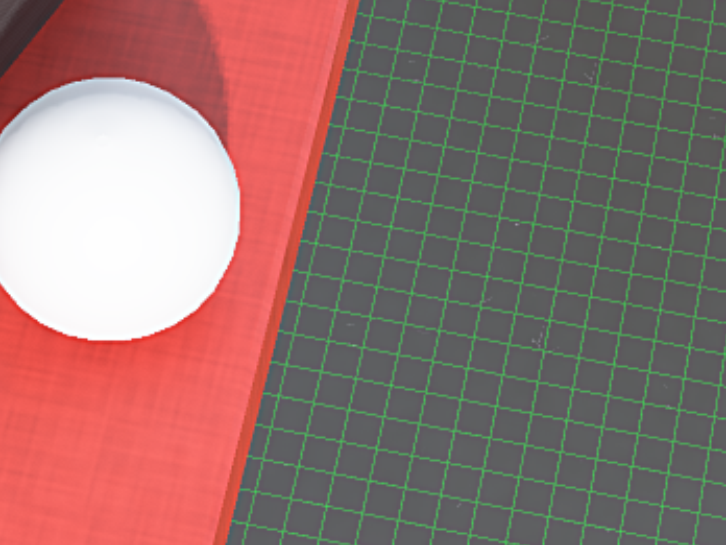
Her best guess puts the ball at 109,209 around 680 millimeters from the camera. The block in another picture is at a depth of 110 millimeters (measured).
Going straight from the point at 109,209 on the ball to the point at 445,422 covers 1074 millimeters.
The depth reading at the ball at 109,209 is 589 millimeters.
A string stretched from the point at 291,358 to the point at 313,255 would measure 70 millimeters.
